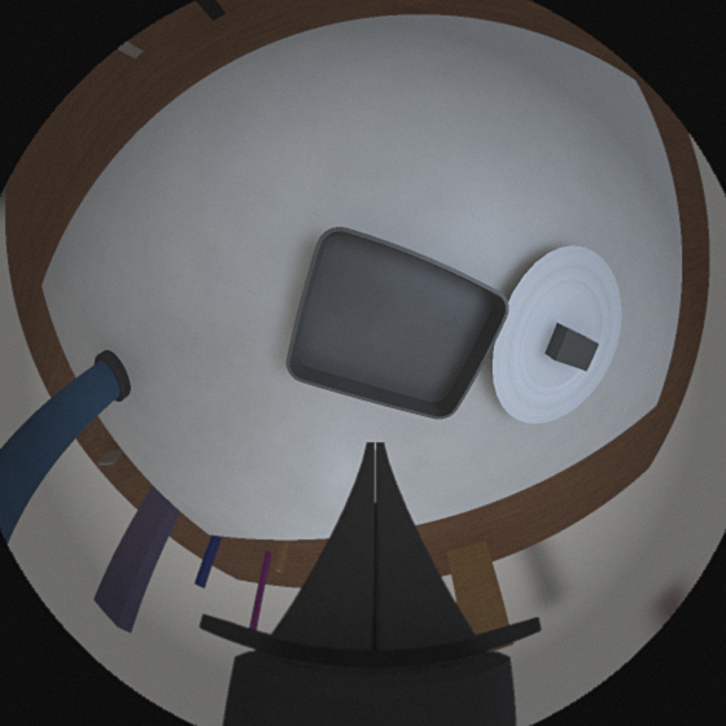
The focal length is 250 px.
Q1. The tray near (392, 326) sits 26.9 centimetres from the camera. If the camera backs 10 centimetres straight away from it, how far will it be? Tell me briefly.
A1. It works out to 36.9 centimetres.

